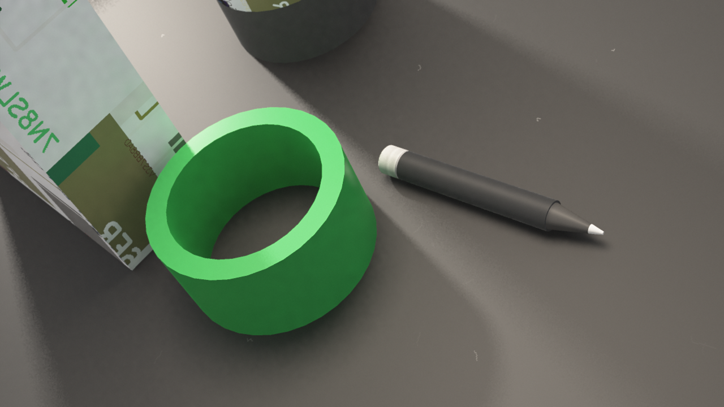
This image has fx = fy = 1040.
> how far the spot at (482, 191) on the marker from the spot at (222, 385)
approximately 14.6 cm
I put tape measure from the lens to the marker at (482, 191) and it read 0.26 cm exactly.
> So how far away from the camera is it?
About 46.9 cm, going by the photo. Is 0.26 cm a typo?
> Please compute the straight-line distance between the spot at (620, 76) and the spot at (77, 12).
approximately 25.4 cm
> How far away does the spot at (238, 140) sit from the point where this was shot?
approximately 49.9 cm
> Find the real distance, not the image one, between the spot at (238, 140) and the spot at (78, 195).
approximately 7.9 cm
